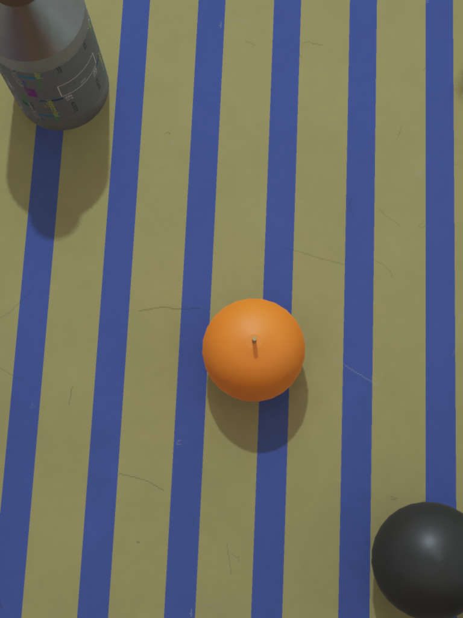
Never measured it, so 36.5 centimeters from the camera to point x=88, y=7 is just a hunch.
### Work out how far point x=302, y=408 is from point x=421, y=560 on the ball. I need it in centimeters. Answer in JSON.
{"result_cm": 12.2}

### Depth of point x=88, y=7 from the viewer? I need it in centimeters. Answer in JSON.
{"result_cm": 63}

